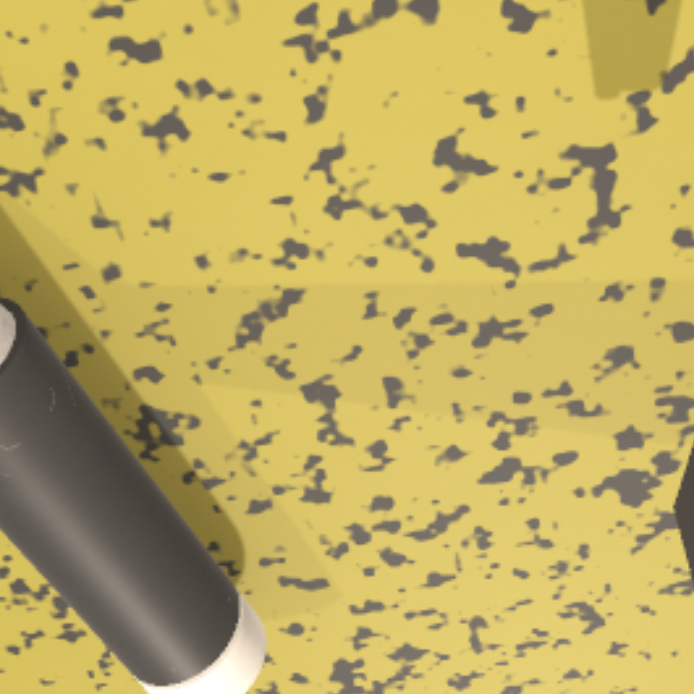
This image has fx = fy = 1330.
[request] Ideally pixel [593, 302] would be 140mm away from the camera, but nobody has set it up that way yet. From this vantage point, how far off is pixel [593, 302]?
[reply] ~151mm.
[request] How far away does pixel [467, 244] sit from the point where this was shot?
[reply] ~144mm.
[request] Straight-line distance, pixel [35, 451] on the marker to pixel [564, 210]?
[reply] ~61mm.
